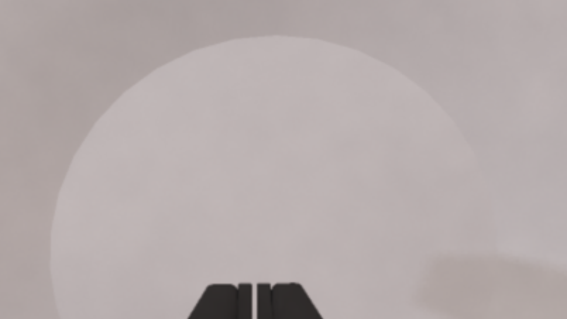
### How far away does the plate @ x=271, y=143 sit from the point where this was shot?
Approx. 11.7 cm.

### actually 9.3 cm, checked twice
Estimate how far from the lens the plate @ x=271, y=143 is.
9.3 cm.

